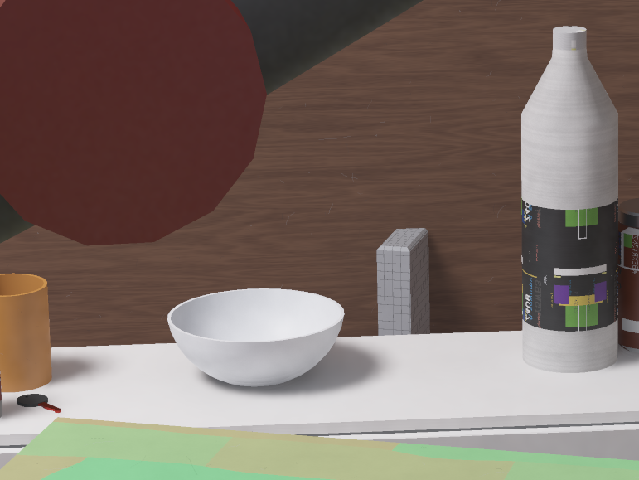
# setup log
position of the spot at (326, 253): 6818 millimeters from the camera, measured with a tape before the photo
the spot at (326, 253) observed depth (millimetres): 6818
